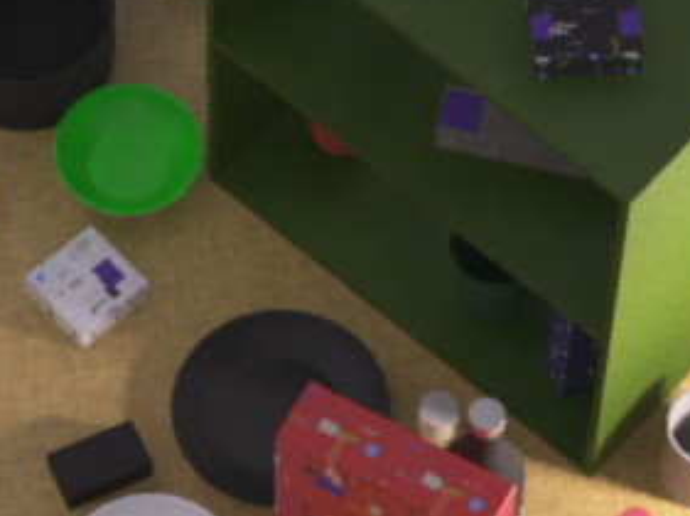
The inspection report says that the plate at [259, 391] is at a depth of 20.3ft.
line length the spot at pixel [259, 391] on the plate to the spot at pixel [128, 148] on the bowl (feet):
1.2
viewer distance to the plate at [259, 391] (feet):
20.3
